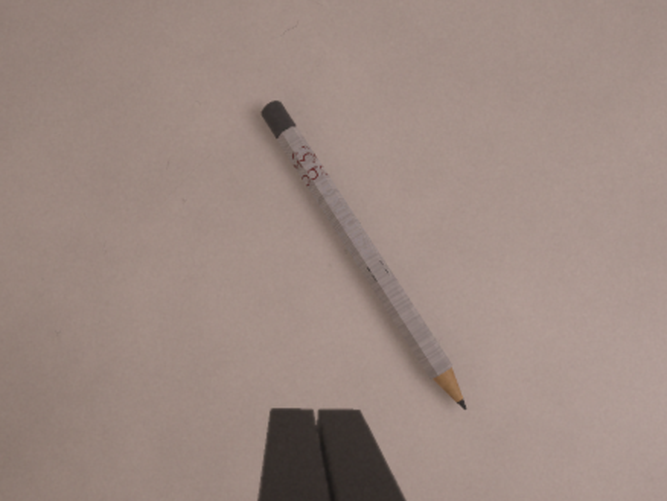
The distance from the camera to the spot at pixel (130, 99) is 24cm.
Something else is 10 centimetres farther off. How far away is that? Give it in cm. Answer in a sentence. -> That would be 34 centimetres.
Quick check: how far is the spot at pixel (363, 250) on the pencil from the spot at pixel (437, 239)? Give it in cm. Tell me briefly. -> Straight line: 3.1 centimetres.
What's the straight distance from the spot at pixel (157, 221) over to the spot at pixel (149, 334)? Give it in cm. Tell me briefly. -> Straight line: 4.3 centimetres.
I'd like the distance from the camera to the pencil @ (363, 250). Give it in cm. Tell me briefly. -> 22.1 centimetres from the camera.
